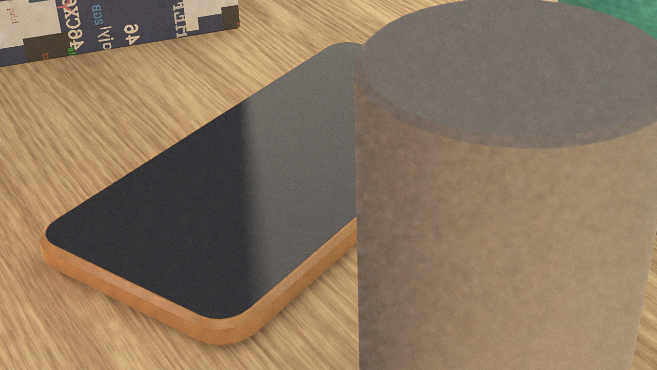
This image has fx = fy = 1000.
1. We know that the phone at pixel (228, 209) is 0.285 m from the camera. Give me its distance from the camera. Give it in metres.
Relative to the camera, the phone at pixel (228, 209) sits at a depth of 0.285 m.
